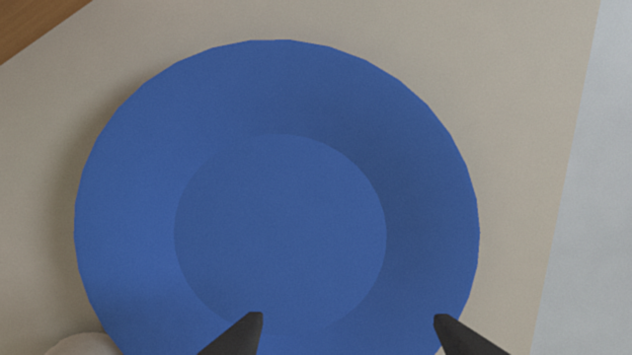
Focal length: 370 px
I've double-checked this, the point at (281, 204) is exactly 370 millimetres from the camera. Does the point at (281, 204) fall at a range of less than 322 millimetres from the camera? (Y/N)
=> N
